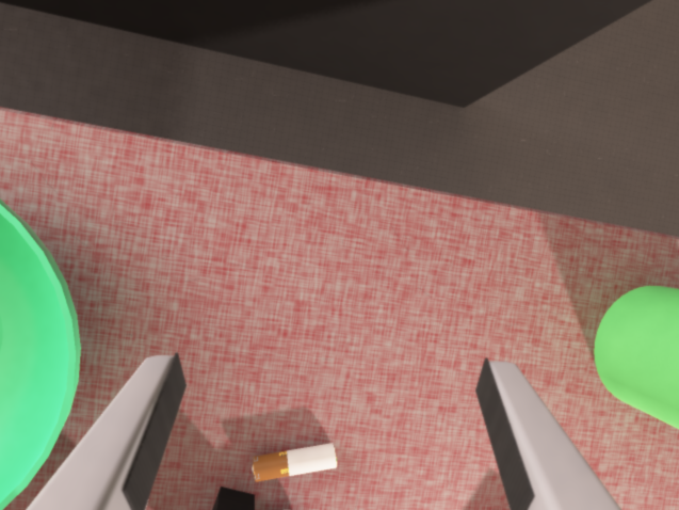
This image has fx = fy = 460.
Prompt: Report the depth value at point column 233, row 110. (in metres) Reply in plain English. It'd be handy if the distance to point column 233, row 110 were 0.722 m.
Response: Along the camera's viewing axis, point column 233, row 110 is 0.919 m out.

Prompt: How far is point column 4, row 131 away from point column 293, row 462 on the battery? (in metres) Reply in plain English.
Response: A straight line from point column 293, row 462 on the battery to point column 4, row 131 would be 0.249 m long.

